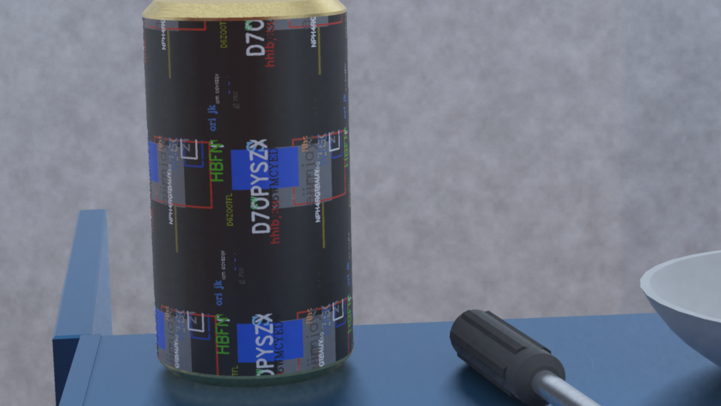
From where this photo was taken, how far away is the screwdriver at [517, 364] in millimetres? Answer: approx. 490 mm
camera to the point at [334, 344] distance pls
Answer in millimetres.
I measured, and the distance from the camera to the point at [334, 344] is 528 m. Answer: I think there's been a mix-up: it looks like 528 mm, not 528 m.
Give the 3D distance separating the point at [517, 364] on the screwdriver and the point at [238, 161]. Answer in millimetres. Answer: approx. 105 mm
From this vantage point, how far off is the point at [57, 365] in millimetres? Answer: approx. 589 mm
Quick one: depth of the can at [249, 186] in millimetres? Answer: approx. 504 mm
